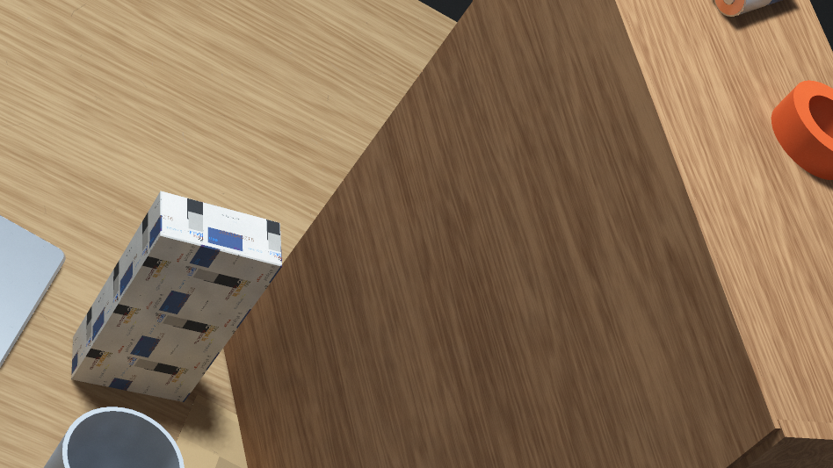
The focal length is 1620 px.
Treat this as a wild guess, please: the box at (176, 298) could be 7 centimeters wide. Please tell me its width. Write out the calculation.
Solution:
Distance from the camera ≈ 109.3 cm
Endpoints: (116, 265), (232, 335)
Span in pixels = √((232 - 116)² + (335 - 265)²) = 135 px
True span = distance from the camera × span in pixels / focal length = 109.3 × 135 / 1620 = 9.1 cm
